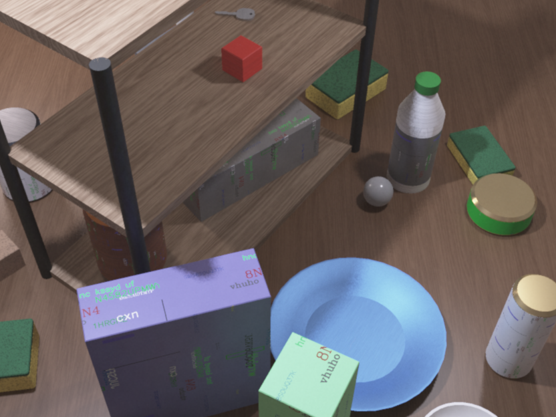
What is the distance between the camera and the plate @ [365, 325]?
90.4 centimeters

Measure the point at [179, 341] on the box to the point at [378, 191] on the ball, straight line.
40.1 centimeters

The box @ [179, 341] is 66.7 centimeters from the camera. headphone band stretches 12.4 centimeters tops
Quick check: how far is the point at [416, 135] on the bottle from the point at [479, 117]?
21.4 centimeters

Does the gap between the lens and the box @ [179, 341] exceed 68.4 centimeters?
no

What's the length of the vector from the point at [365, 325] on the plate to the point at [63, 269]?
35.7 centimeters

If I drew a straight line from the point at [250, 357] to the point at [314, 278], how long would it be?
18.5 centimeters

